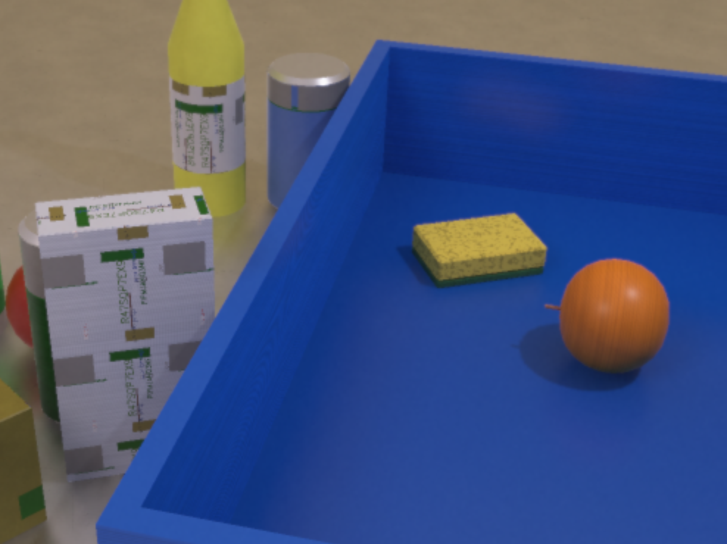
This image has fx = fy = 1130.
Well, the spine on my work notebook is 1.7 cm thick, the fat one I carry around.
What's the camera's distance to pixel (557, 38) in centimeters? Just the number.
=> 133.5
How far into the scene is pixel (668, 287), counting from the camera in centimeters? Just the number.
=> 85.6
